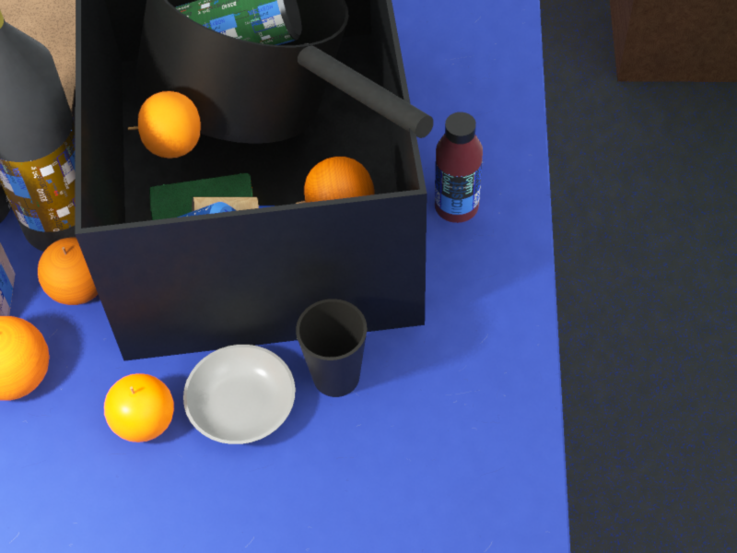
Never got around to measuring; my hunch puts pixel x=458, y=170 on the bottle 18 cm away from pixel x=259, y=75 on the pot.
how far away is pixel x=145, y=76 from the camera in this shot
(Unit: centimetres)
129 cm
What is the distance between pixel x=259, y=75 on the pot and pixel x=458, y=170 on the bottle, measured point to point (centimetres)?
22 cm
